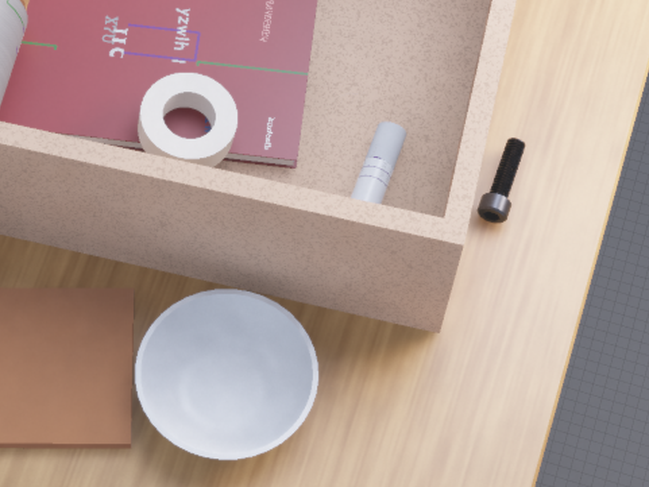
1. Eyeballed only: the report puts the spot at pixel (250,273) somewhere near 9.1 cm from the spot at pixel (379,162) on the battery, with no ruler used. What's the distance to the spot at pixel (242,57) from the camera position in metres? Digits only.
1.218
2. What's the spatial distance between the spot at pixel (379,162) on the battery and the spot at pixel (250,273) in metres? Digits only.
0.107
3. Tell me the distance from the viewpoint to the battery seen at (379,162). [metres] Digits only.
1.183
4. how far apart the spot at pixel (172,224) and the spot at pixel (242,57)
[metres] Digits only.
0.155
